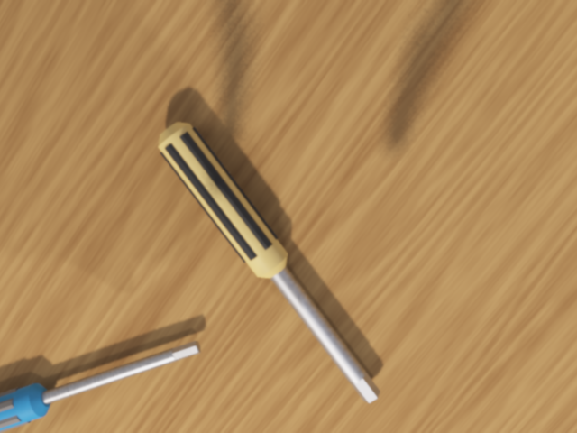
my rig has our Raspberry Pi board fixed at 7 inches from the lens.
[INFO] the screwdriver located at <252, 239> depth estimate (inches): 9
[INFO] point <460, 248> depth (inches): 9
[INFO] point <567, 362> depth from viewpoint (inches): 9
